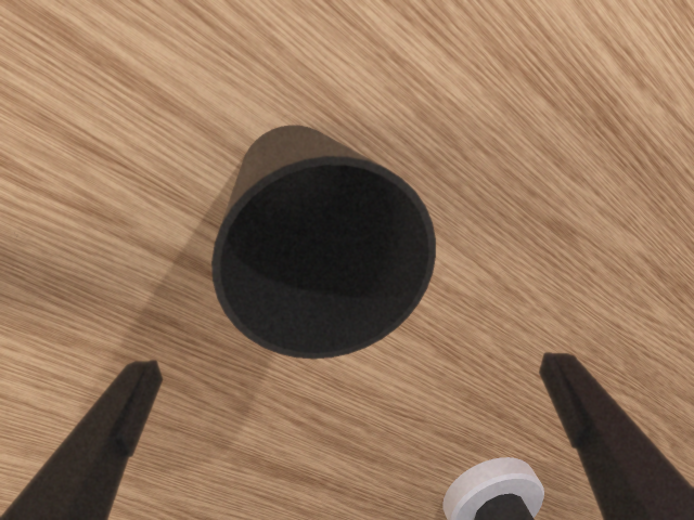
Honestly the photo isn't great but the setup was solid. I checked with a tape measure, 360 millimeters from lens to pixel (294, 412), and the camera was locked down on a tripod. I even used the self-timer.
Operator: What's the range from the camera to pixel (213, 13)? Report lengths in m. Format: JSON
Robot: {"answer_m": 0.235}
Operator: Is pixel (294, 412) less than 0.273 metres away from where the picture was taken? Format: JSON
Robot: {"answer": false}
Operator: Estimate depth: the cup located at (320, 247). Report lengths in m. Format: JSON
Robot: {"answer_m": 0.266}
